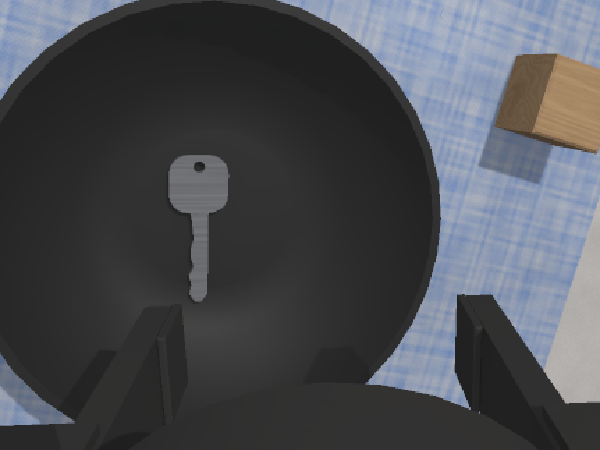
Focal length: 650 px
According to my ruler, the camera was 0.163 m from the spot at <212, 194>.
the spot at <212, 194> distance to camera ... 0.163 m
